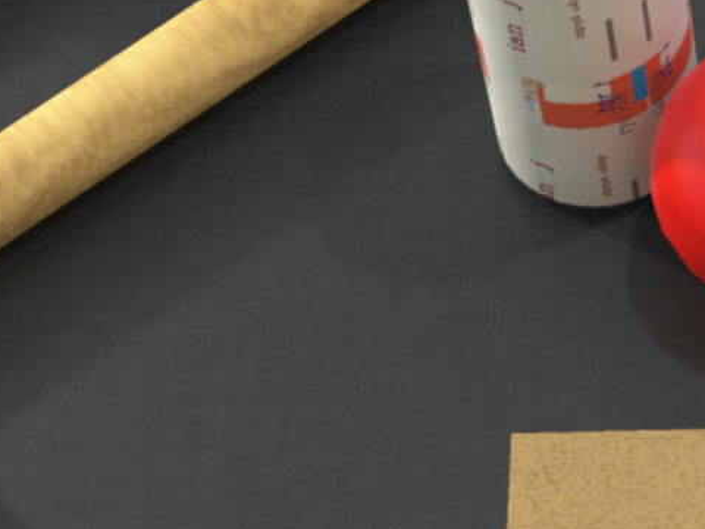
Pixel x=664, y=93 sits 879 millimetres from the camera.
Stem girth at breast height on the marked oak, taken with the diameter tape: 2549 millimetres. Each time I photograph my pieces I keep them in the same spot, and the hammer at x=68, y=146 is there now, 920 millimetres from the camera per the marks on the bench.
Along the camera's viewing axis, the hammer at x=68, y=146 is 920 millimetres out.
